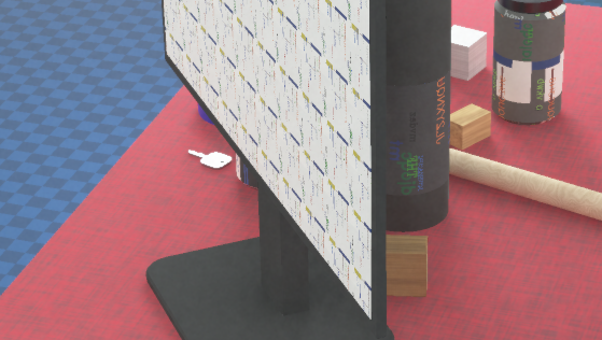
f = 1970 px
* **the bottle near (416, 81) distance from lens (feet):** 5.9
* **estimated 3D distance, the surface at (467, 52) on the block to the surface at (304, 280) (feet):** 1.6
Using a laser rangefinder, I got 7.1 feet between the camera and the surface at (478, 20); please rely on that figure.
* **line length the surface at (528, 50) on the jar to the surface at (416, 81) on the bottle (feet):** 0.8
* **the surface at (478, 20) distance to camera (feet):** 7.1
